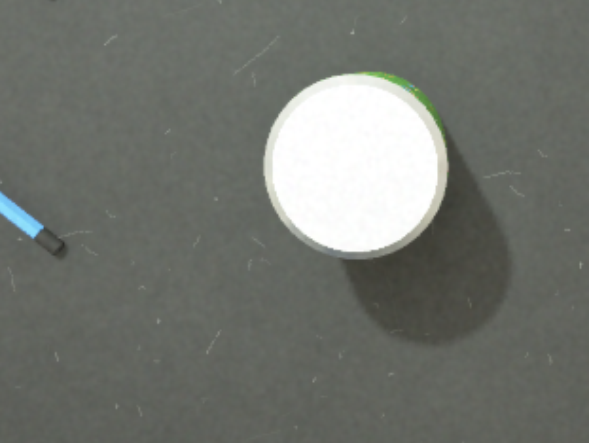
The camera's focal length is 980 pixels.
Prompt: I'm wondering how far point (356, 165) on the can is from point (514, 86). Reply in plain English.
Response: approx 13.3cm

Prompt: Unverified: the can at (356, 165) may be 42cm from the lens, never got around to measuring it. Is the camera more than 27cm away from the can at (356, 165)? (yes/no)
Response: yes

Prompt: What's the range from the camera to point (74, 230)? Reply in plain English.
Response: Maybe 52.9cm.

